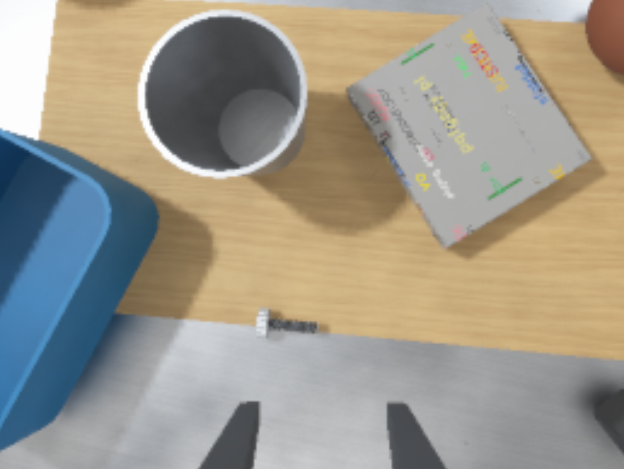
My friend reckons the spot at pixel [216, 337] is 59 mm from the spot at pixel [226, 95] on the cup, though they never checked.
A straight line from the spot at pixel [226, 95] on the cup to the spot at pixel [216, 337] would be 155 mm long.
